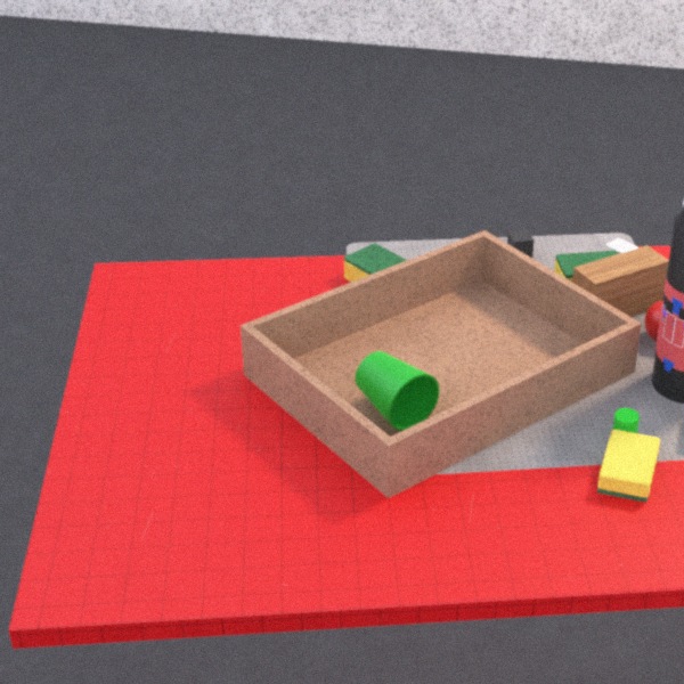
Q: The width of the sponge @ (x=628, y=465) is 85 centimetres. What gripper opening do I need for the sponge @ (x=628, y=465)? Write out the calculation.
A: 85 centimetres can't be right, so I'll go by the picture.
Depth ≈ 145.2 cm
Edges: (603, 460), (654, 470)
Apparent span = √((654 − 603)² + (470 − 460)²) = 52 px
Focal length ≈ 1280 px
Physical span = depth × apparent span / focal length = 145.2 × 52 / 1280 = 5.9 cm
